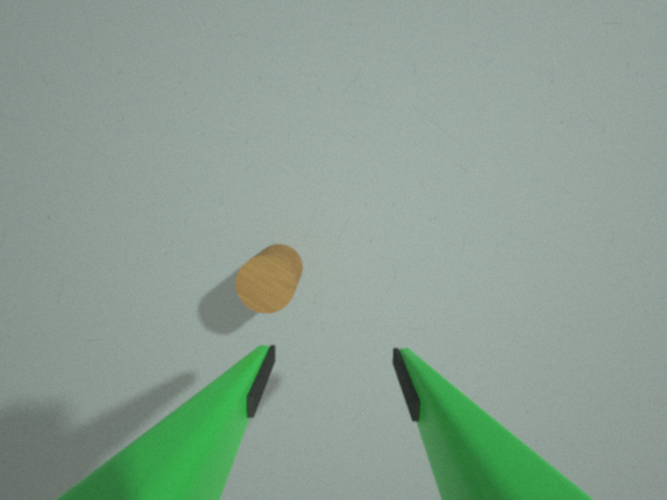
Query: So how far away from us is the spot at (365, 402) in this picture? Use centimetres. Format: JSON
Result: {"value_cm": 21.8}
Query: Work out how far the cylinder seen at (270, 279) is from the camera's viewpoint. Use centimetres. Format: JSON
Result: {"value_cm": 15.9}
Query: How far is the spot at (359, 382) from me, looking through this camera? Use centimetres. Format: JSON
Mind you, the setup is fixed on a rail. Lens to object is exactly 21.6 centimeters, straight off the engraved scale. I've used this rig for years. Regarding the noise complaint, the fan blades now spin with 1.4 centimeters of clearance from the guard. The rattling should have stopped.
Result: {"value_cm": 21.6}
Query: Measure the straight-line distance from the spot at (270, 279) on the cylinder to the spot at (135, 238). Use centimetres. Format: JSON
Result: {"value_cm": 10.5}
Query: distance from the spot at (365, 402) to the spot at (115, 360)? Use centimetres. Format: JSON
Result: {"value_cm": 17.6}
